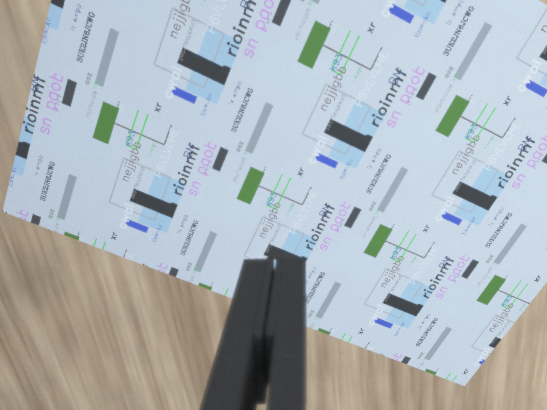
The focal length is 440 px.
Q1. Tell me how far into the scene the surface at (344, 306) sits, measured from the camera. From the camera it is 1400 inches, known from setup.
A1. It looks closer to 10.3 inches, so I'd double-check that 1400 inches.

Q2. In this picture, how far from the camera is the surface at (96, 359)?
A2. 11.2 inches from the camera.

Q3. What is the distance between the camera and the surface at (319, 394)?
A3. About 11.3 inches.

